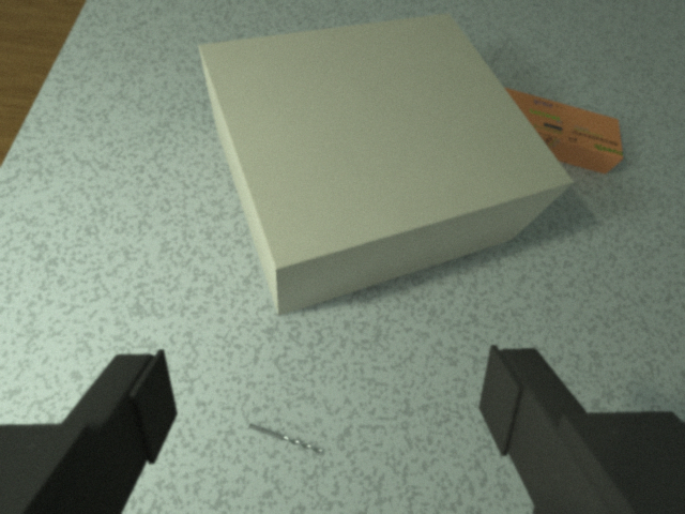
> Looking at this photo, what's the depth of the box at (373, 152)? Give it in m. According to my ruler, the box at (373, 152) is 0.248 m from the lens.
Depth: 0.248 m.
